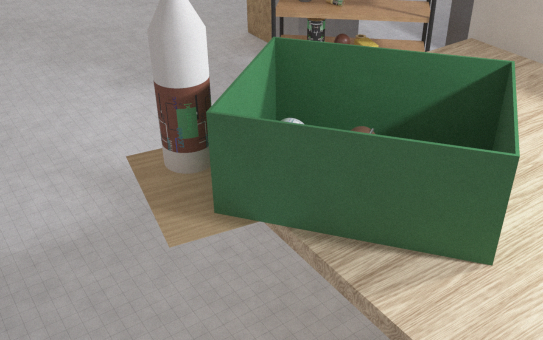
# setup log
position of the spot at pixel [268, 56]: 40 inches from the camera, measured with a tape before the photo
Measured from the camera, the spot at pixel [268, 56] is 40 inches away.
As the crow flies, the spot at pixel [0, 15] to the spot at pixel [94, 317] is 108 inches.
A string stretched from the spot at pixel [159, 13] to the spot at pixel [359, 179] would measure 15 inches.
